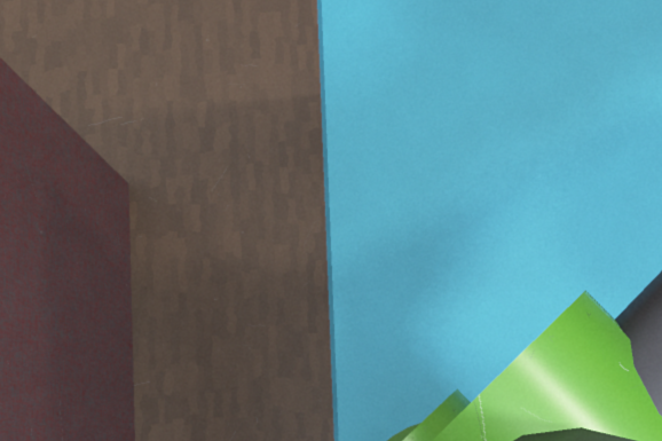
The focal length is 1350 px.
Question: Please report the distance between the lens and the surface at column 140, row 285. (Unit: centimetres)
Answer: 138 centimetres.

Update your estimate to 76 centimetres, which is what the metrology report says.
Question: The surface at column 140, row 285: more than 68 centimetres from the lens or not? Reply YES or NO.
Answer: YES.

